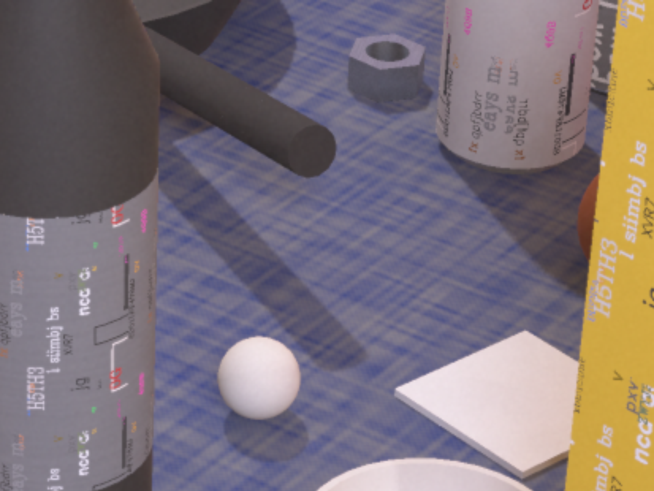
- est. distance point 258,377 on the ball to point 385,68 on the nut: 27.6 cm.
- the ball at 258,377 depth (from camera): 113.6 cm.
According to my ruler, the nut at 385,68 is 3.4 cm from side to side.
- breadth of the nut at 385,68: 3.4 cm.
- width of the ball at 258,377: 3.1 cm.
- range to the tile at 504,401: 117.8 cm.
